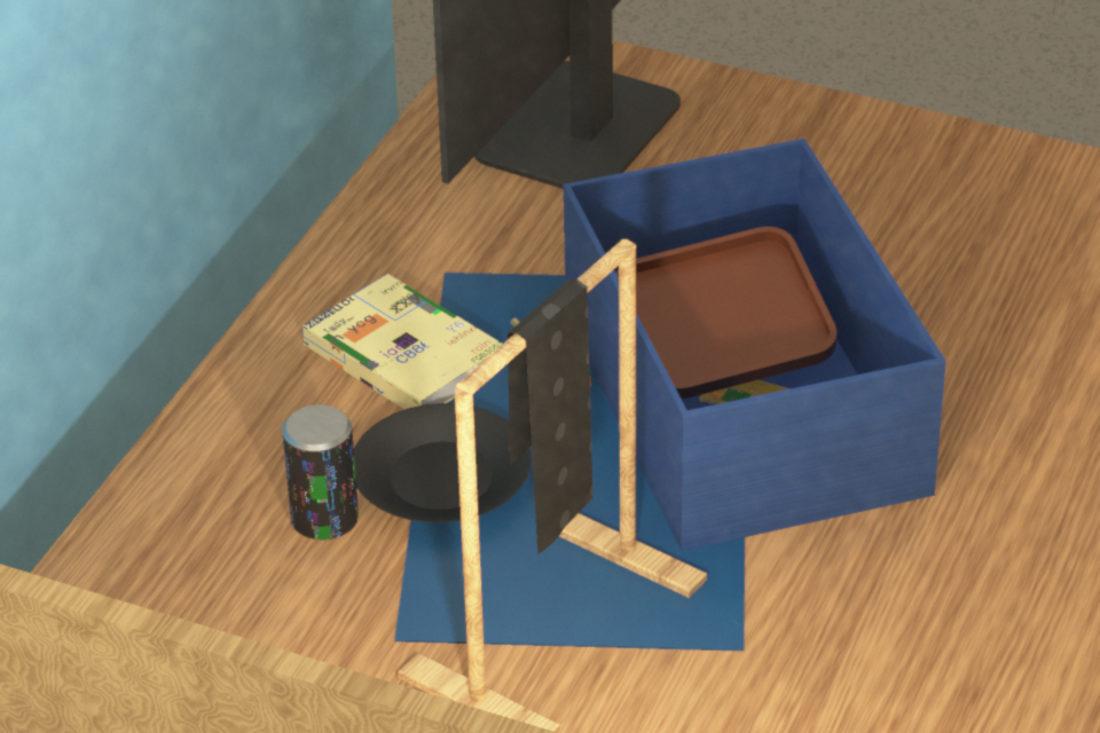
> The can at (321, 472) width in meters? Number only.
0.06
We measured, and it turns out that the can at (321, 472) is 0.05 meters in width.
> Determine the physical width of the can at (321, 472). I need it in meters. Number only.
0.05
